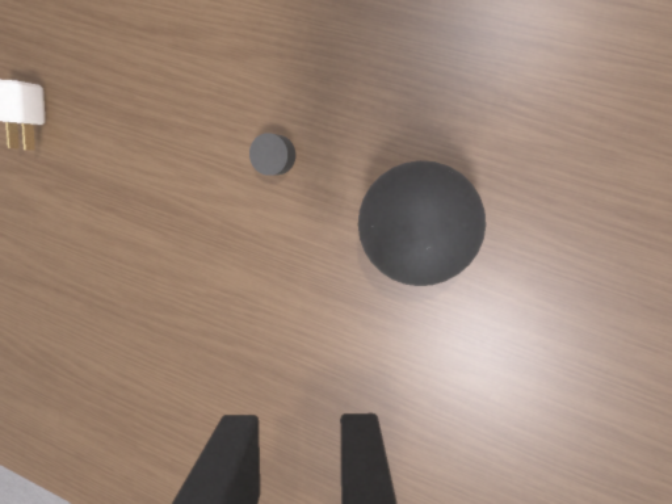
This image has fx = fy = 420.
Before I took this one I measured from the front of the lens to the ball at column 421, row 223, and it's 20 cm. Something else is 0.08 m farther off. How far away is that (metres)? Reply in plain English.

That comes to 0.28 m.

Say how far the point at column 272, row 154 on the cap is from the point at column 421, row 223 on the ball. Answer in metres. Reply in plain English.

Straight line: 0.117 m.

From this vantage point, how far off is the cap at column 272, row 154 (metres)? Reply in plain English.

It's 0.268 m away.

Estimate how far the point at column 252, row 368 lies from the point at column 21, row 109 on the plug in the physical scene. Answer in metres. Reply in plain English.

0.253 m

